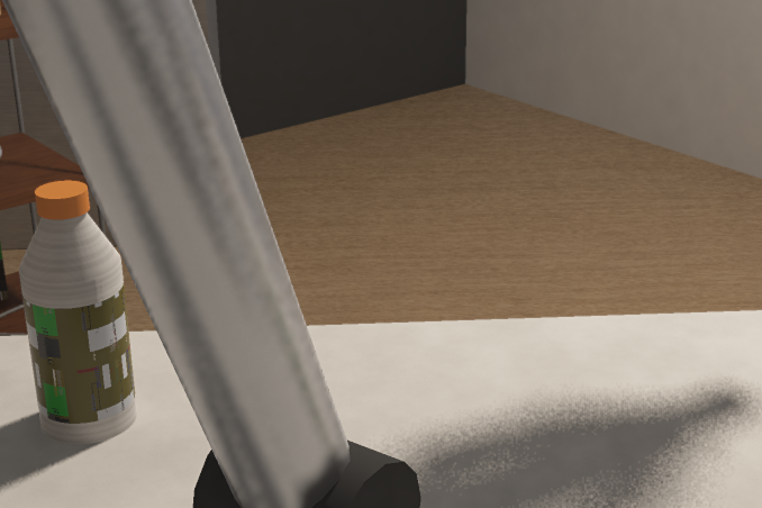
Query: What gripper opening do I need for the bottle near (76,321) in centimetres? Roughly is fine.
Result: ~6cm
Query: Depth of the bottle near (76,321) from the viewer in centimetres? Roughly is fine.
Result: ~72cm
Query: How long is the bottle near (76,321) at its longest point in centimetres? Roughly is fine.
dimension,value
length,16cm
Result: 16cm
